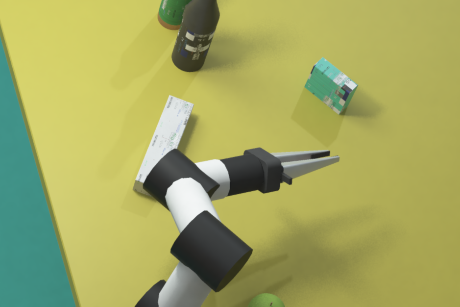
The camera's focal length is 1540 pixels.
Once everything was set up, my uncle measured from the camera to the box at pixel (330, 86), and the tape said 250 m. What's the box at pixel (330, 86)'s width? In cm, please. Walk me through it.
250 m can't be right, so I'll go by the picture.
Depth: about 270.8 cm
Edges: (311, 70), (350, 101)
Span in the image = sqrt((350 - 311)^2 + (101 - 70)^2) = 50 px
True span = depth * span in the image / focal length = 270.8 * 50 / 1540 = 8.8 cm
